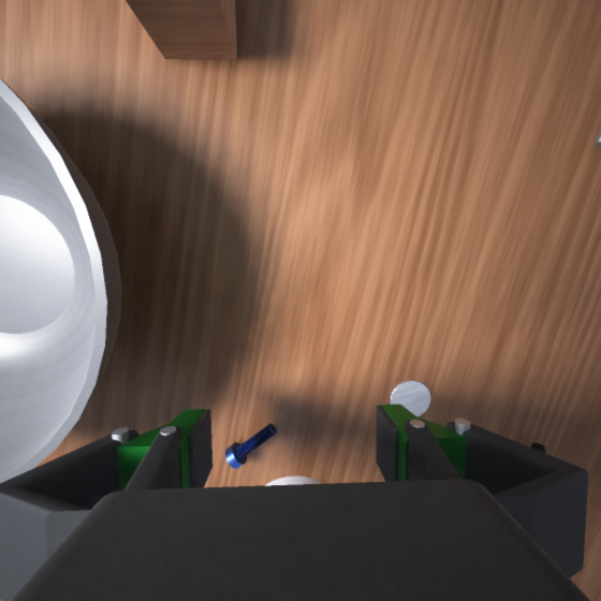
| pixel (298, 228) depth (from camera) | 12.8 cm |
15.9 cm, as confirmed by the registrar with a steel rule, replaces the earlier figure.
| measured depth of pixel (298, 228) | 15.9 cm |
